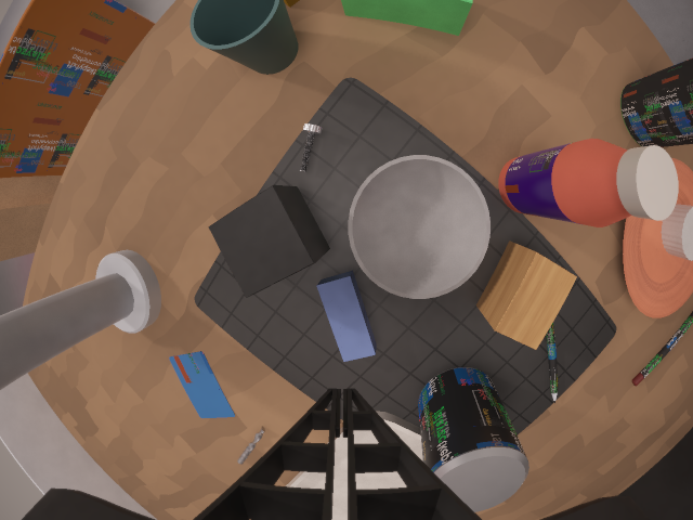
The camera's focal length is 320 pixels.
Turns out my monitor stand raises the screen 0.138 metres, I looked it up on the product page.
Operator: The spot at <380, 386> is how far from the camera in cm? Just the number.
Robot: 27.4
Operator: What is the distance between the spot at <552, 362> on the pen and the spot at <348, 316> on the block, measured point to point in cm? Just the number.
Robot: 19.7
